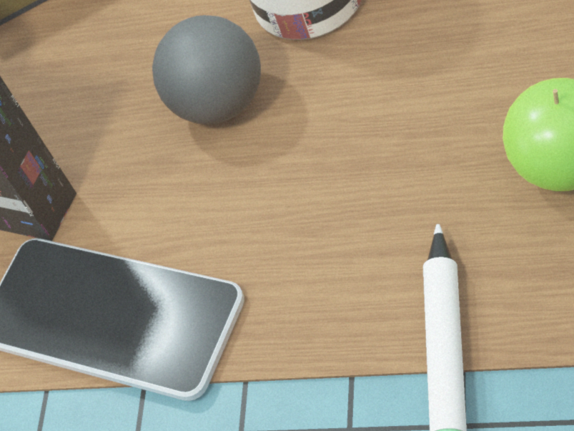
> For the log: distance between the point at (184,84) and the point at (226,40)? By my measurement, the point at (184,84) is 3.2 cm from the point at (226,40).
3.2 cm.
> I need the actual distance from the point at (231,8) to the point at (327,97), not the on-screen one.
Approximately 9.7 cm.
